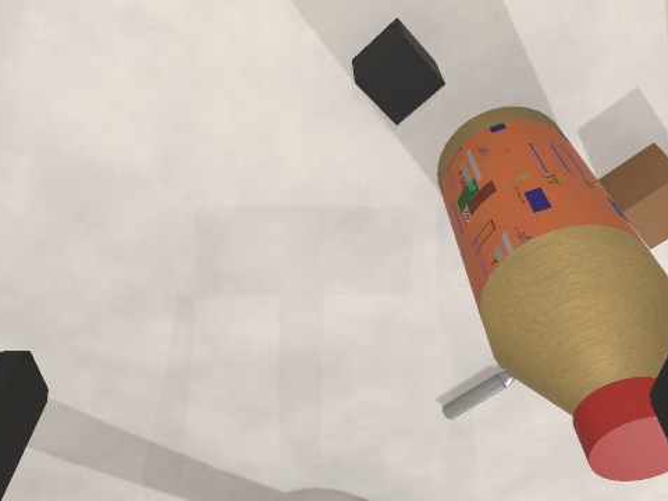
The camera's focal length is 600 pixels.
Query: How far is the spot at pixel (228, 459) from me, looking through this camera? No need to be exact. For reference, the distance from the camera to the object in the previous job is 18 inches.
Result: about 17 inches
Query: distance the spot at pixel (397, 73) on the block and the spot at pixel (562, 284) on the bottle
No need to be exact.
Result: about 4 inches
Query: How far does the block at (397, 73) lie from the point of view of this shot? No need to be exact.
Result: about 9 inches
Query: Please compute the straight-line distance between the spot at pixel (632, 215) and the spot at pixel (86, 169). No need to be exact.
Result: about 10 inches
